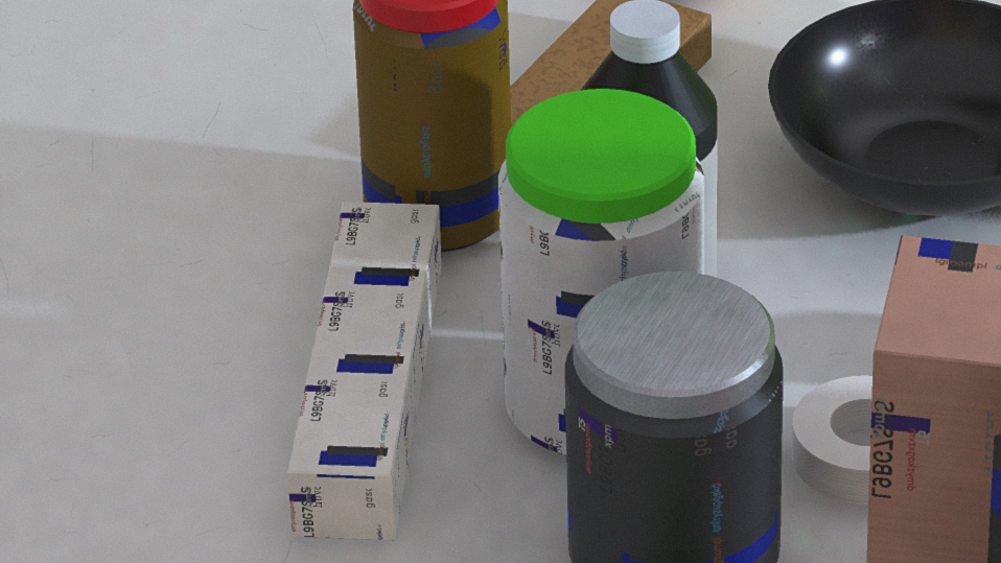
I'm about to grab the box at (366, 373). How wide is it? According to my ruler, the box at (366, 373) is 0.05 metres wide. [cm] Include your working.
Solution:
Actual span ~ 5.0 cm (as stated)
No estimate is needed, so the answer is 5.0 cm.
